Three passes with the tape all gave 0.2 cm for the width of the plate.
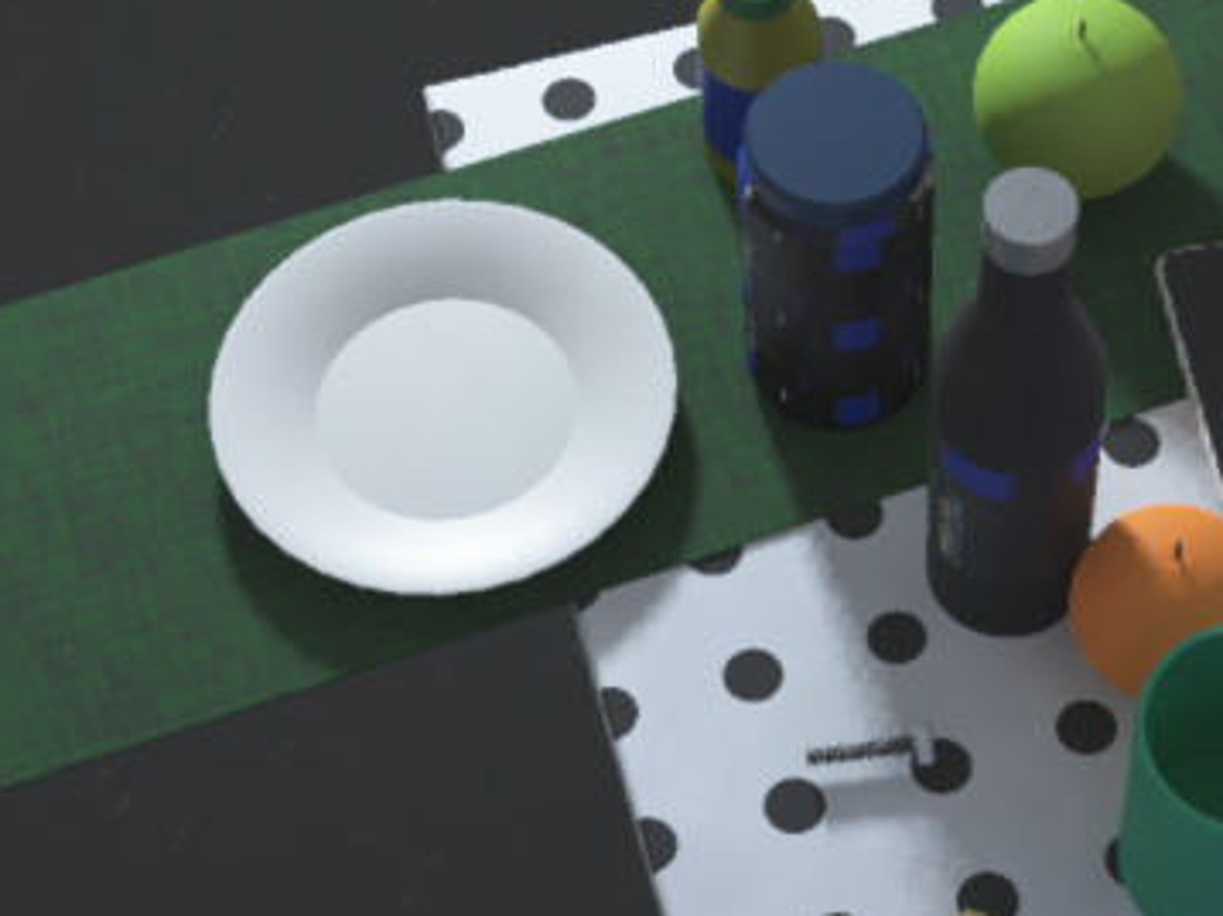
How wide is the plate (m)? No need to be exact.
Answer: I think there's been a mix-up: it looks like 0.2m, not 0.2 cm.
